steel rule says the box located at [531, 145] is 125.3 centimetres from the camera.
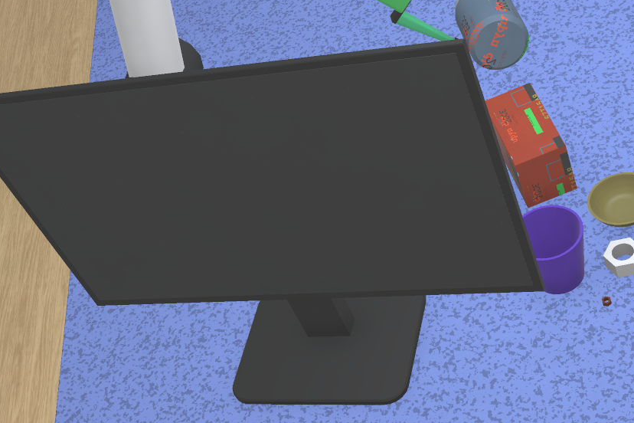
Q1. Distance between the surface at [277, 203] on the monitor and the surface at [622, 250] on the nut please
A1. 36.8 centimetres

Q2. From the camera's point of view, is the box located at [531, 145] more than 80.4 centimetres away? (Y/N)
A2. Y

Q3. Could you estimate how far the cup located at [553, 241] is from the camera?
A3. 121.3 centimetres

